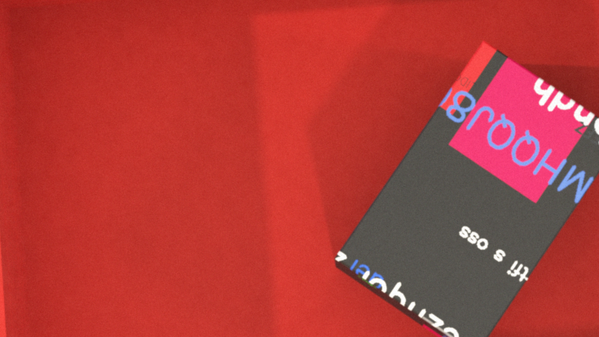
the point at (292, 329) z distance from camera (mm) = 1005
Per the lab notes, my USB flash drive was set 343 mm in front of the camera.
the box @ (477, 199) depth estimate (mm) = 947
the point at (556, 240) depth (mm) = 1006
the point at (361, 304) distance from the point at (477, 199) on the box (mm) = 92
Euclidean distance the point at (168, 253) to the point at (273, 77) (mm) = 97
